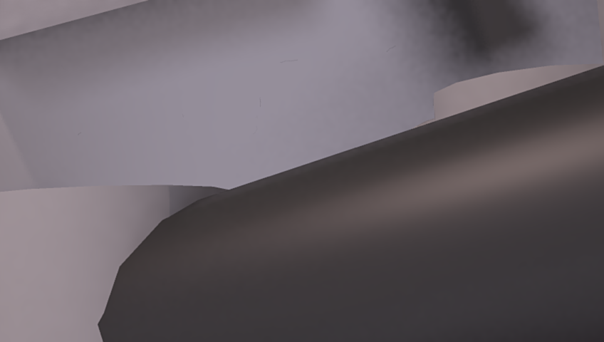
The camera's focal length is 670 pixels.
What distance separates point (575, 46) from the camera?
It's roughly 21.8 inches from the lens.
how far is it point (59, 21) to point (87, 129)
Looks like 3.5 inches.
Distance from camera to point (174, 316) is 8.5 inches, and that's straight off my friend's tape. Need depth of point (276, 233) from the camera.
The depth is 8.1 inches.
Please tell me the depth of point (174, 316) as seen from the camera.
The answer is 8.5 inches.
